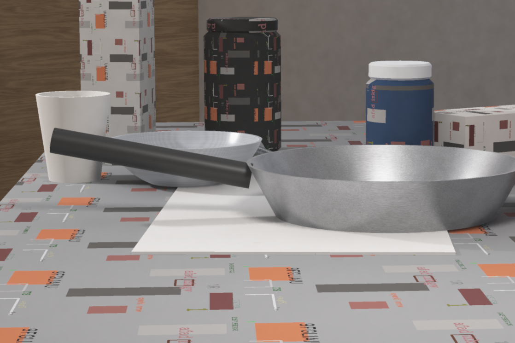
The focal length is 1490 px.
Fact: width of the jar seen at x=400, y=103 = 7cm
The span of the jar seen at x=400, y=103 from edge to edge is 7cm.
